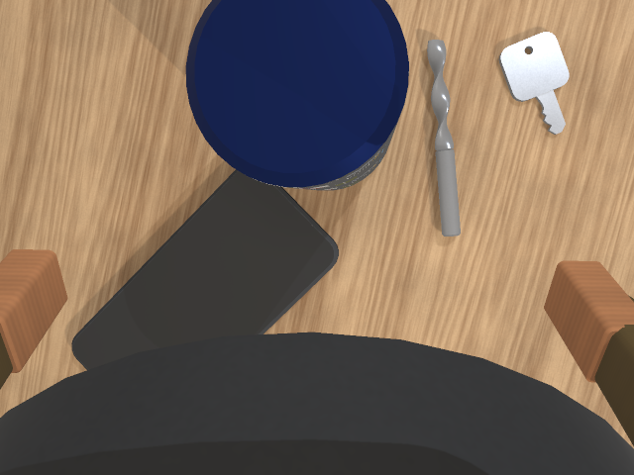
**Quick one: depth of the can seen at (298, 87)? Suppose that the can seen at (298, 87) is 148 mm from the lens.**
148 mm.

